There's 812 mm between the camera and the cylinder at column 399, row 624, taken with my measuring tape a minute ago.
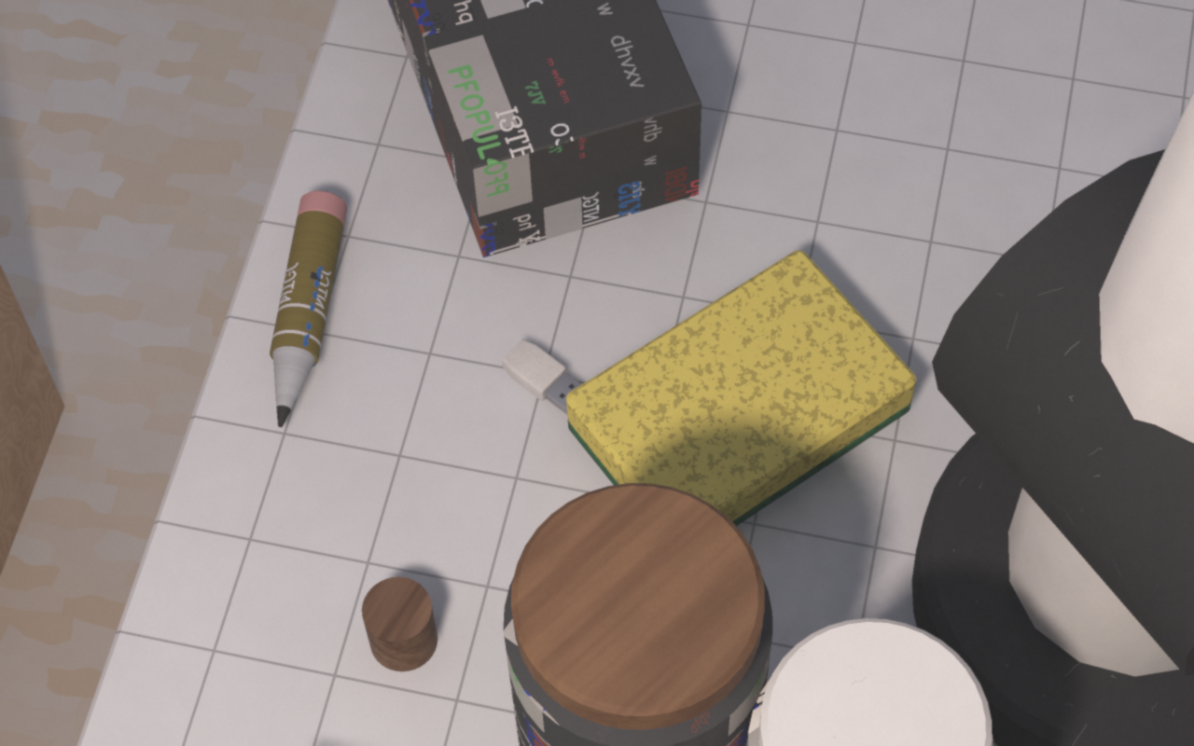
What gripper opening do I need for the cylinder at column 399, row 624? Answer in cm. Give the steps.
Distance ≈ 81.2 cm, as given
Endpoints: (367, 632), (433, 616)
Apparent size = √((433 − 367)² + (632 − 616)²) = 68 px
Focal length ≈ 2330 px
Actual size = distance × apparent size / focal length = 81.2 × 68 / 2330 = 2.4 cm
